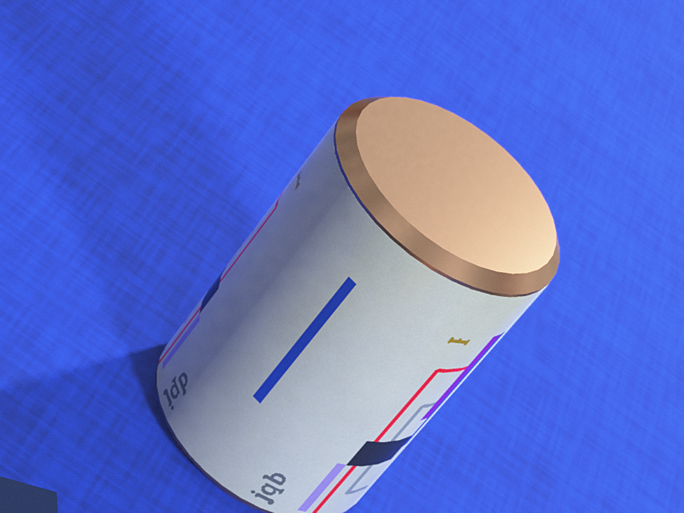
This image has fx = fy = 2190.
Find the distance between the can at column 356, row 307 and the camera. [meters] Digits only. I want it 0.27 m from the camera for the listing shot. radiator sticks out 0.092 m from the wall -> 0.586
